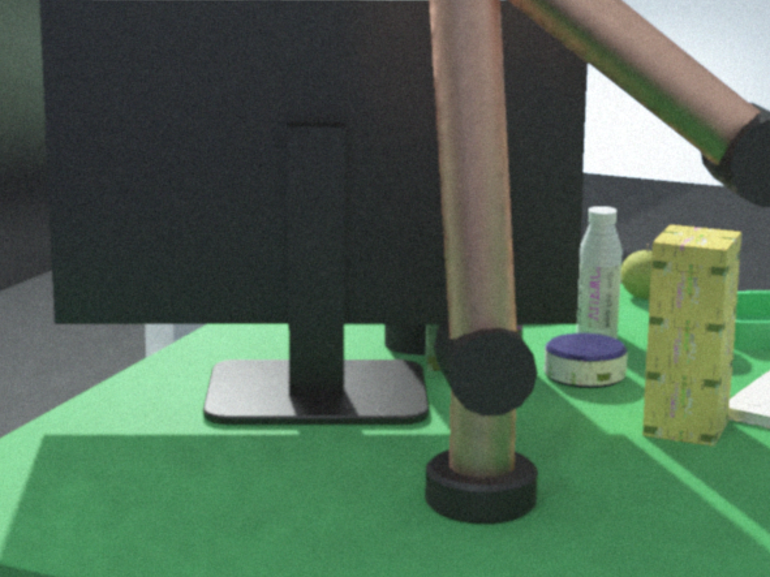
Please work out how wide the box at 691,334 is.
0.08 m
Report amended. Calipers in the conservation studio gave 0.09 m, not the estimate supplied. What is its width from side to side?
0.09 m
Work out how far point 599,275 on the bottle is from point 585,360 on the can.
0.19 m
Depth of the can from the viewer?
1.95 m
